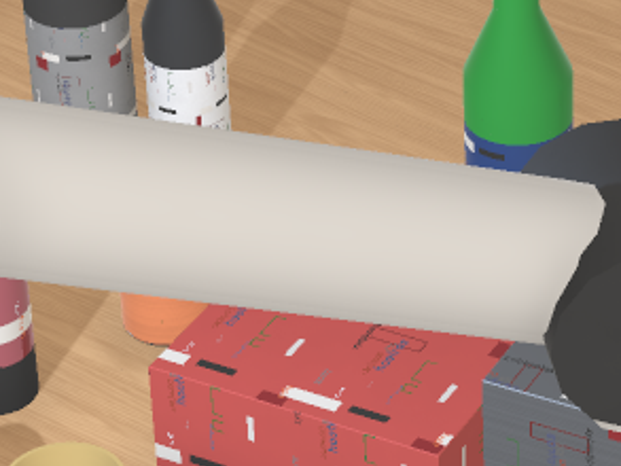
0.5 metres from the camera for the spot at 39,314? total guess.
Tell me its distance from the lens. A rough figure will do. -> 2.7 metres
